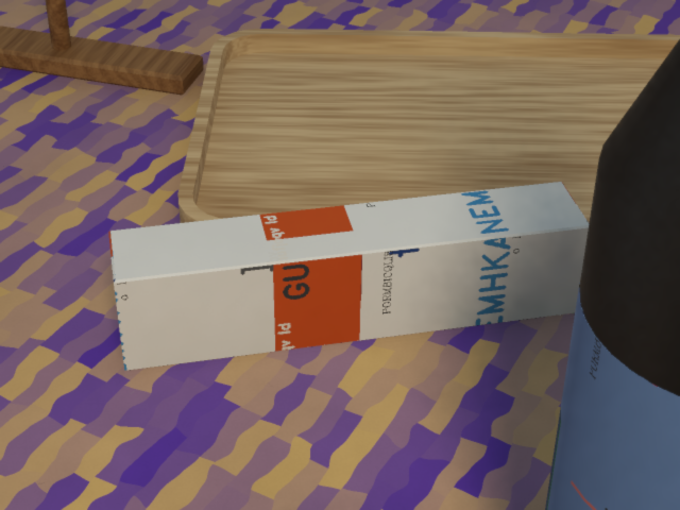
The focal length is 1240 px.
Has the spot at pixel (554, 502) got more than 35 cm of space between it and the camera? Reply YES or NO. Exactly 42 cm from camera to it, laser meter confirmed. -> YES
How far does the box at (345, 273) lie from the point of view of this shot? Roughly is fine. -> 63 cm
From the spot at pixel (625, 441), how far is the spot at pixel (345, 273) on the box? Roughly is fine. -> 28 cm
